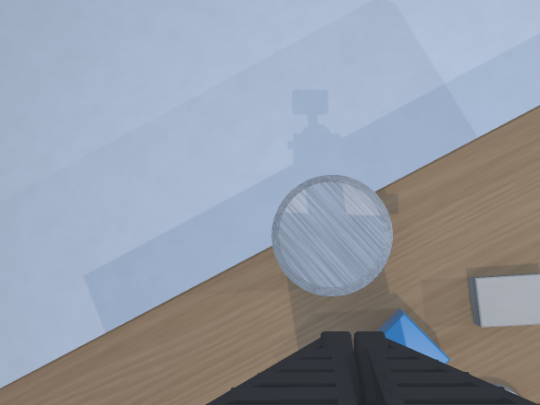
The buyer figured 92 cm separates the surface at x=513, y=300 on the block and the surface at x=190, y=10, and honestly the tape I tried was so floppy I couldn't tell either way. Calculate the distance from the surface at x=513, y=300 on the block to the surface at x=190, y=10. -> 119.8 cm.
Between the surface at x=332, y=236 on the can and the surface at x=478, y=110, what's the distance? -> 101.2 cm.
